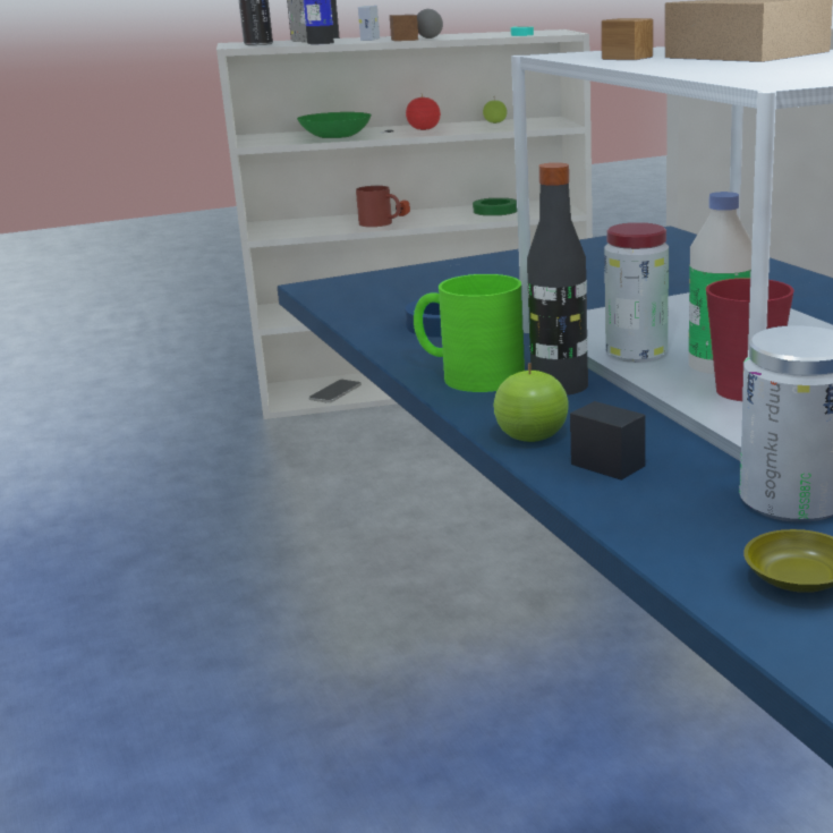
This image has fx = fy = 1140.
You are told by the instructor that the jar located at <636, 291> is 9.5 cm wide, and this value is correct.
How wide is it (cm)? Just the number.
9.5

